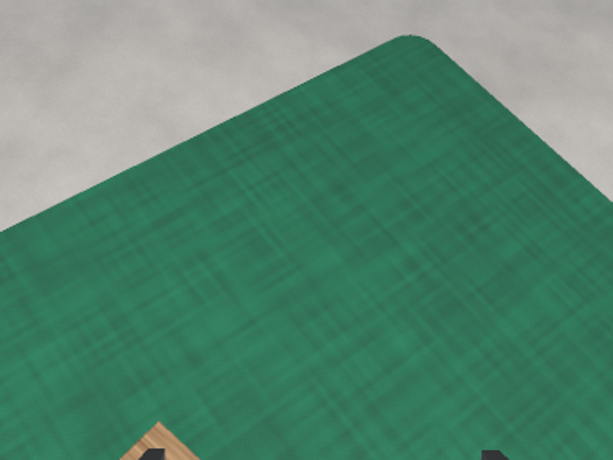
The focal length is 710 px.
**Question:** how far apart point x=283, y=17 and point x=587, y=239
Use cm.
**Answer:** about 18.8 cm

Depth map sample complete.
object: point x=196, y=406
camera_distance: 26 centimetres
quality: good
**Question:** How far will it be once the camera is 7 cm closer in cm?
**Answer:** 19 cm

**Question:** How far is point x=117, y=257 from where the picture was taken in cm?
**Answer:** about 29.1 cm

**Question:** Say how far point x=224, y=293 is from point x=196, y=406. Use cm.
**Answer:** about 4.8 cm

